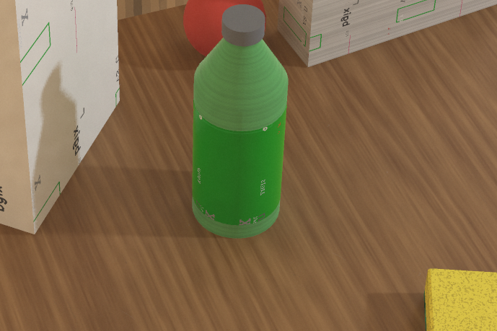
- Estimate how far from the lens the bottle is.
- About 114.4cm
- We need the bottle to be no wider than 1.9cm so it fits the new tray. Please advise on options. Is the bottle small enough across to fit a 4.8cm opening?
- No
